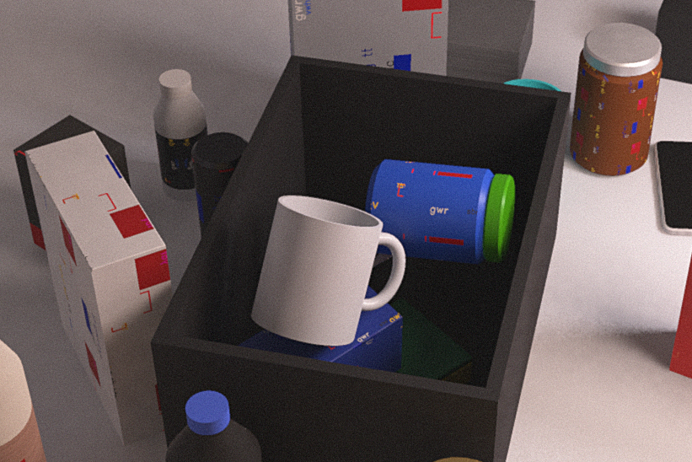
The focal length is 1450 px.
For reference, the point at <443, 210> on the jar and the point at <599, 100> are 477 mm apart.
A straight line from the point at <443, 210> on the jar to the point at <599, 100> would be 477 mm long.
